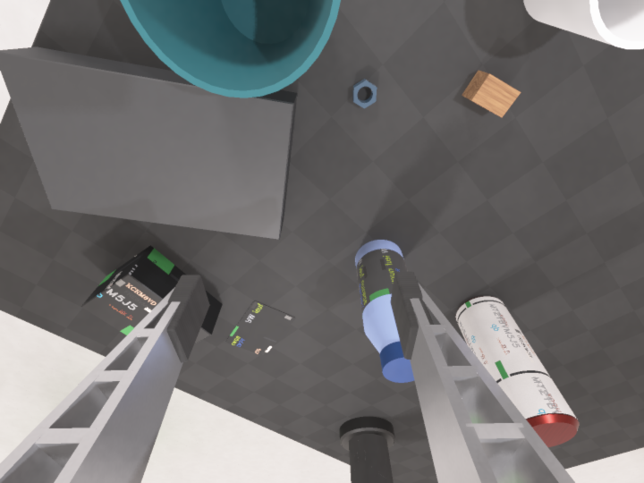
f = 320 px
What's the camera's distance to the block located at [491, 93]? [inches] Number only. 8.4
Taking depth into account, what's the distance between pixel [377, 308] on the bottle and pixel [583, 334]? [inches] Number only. 12.6
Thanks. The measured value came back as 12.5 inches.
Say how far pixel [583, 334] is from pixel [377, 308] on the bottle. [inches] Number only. 12.5
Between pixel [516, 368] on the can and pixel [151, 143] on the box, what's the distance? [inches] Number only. 13.4
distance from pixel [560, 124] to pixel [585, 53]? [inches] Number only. 1.9
